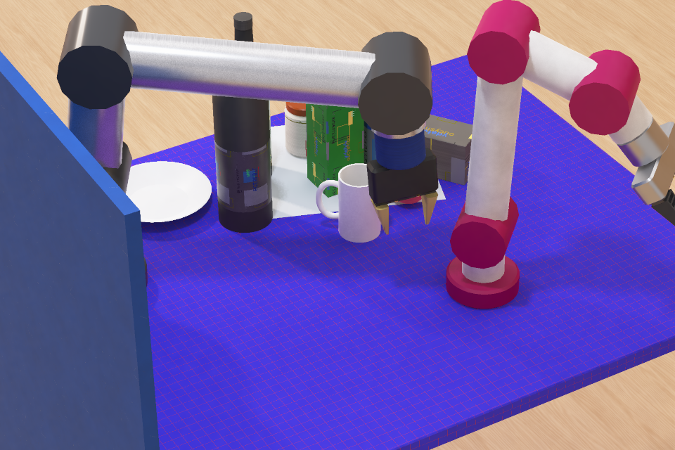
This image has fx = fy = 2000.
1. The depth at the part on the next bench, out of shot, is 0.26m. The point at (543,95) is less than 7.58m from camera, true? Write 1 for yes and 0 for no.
1
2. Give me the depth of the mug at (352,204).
3.14m
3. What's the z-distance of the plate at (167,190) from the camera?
3.3m
